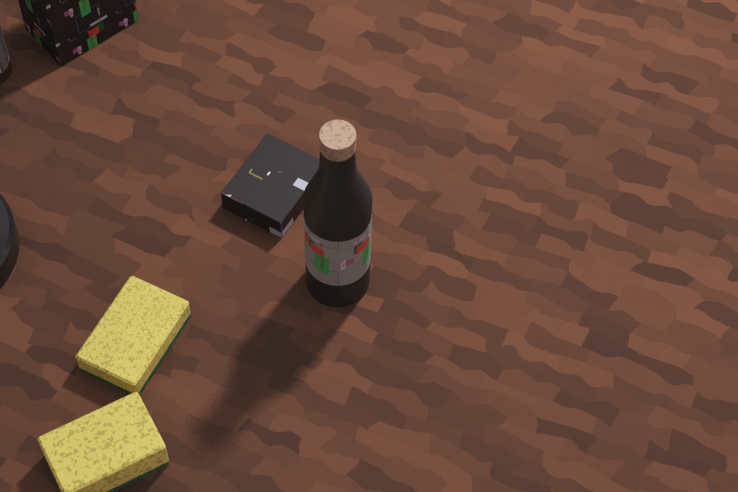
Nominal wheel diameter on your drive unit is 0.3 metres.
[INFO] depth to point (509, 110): 1.5 metres
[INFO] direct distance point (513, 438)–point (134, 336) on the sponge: 0.4 metres
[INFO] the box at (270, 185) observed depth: 1.4 metres
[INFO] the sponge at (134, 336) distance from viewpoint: 1.3 metres
